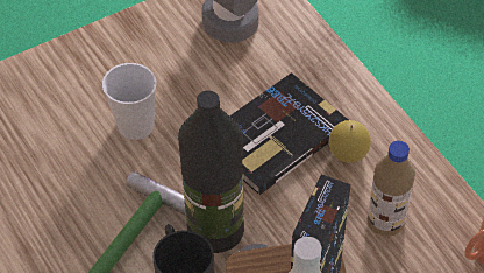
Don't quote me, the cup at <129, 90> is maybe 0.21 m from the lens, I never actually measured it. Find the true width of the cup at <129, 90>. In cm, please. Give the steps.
Depth ≈ 169.9 cm
Endpoints: (107, 101), (155, 101)
Size in the image = 155 - 107 = 48 px
Focal length ≈ 1090 px
True size = depth × size in the image / focal length = 169.9 × 48 / 1090 = 7.5 cm
